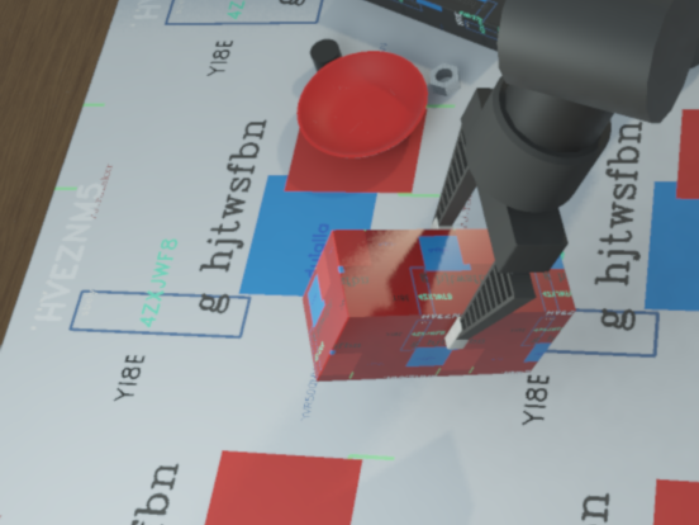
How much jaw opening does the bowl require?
0.12 metres

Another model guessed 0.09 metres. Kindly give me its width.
0.12 metres

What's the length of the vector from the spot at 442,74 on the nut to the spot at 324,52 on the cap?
0.11 metres

